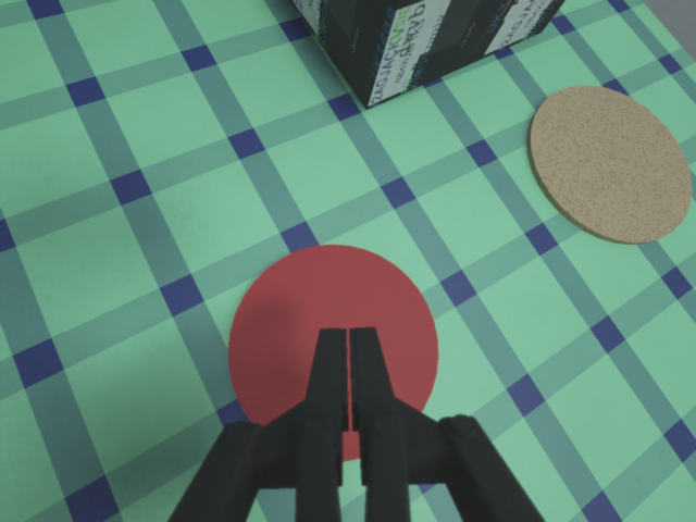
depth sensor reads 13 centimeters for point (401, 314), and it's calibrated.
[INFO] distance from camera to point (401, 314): 13 centimeters
